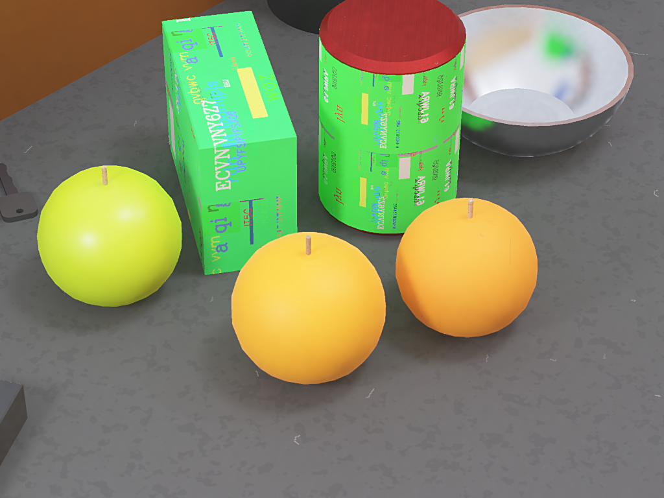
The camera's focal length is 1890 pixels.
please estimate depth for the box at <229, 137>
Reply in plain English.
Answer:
92.2 centimetres or so.
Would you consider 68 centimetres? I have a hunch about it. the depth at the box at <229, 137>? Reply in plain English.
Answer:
92.2 centimetres from the camera.
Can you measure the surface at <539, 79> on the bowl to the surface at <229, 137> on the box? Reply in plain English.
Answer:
It's about 24.2 centimetres.
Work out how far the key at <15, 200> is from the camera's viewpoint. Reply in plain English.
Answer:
100.9 centimetres, roughly.
